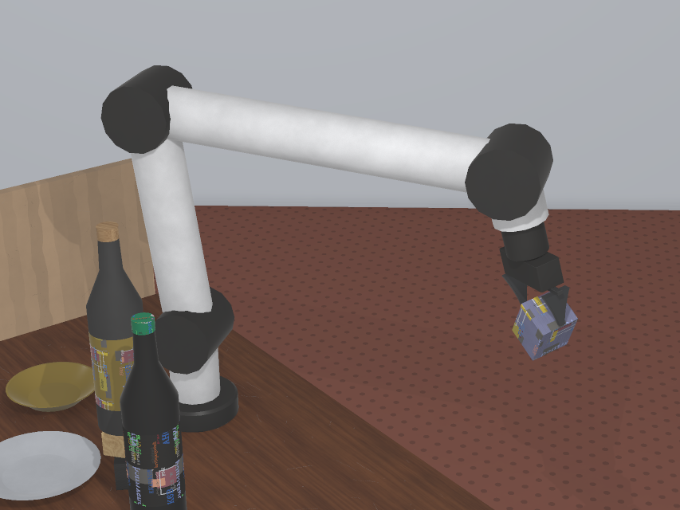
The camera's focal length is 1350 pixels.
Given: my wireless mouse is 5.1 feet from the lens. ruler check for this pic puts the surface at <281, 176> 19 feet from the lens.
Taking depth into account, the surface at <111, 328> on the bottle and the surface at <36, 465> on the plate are 1.2 feet apart.
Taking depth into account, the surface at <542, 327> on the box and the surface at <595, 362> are 7.5 feet apart.
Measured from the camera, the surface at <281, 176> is 19 feet away.
